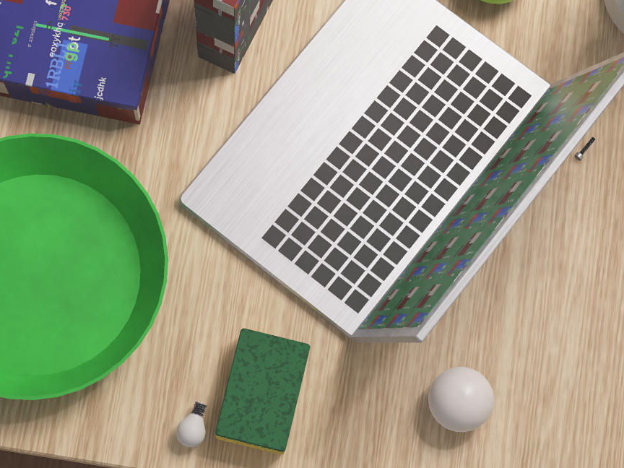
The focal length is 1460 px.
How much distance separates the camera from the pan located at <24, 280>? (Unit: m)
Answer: Somewhere near 1.31 m.
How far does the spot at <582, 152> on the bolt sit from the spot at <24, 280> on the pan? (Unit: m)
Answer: My estimate is 0.53 m.
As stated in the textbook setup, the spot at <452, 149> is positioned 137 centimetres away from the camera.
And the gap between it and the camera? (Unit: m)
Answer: You said it's 1.37 m.
